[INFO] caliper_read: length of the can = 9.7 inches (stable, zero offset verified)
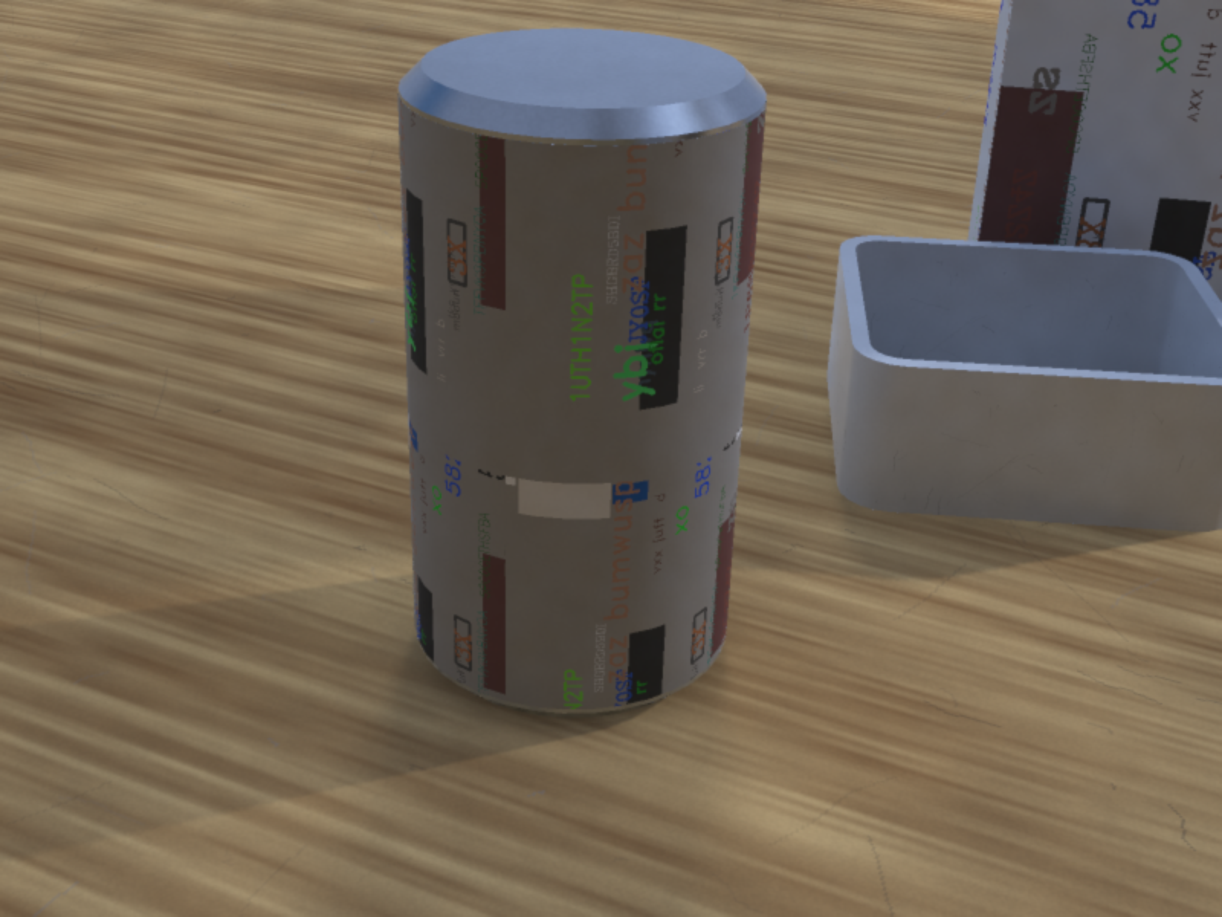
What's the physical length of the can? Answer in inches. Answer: 9.7 inches
